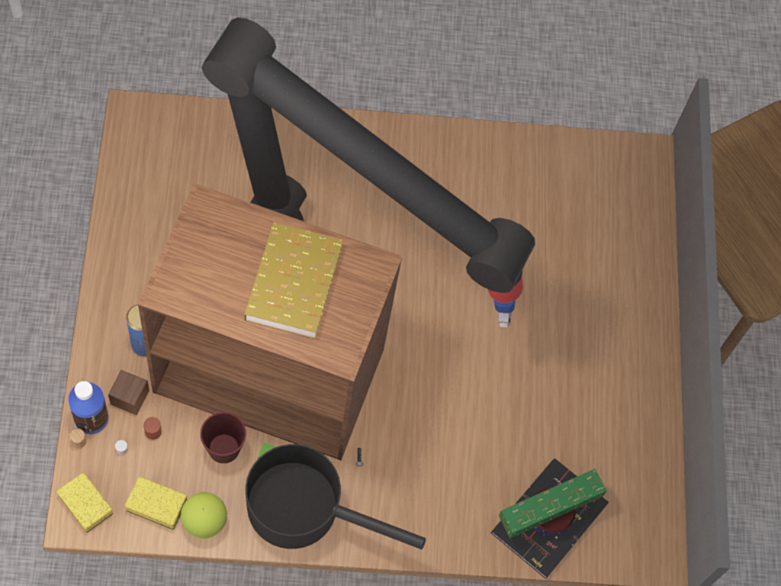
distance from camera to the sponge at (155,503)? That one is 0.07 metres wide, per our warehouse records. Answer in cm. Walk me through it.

Actual span = 7.0 cm (your figure)
Opposite edges: (148, 520), (162, 485)
Apparent span = sqrt((162 - 148)^2 + (520 - 485)^2) = 38 px
Focal length: about 1560 px
Distance from the camera = focal length * actual span / apparent span = 1560 * 7.0 / 38 = 287.4 cm
